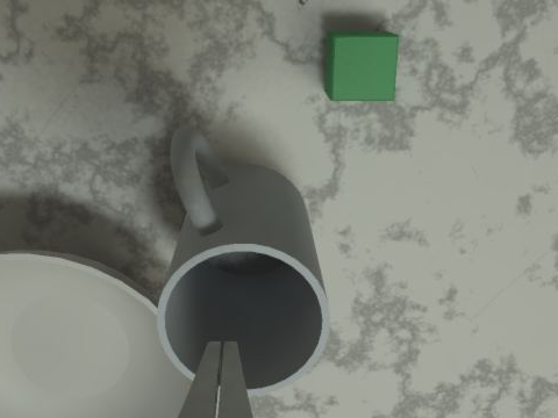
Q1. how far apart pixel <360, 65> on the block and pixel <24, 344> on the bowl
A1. The distance is about 244 mm.

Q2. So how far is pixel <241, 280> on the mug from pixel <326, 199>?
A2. Somewhere around 64 mm.

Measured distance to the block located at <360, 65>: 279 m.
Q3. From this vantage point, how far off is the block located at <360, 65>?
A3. It looks closer to 279 mm, so I'd double-check that 279 m.

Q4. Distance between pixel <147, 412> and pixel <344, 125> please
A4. Close to 199 mm.

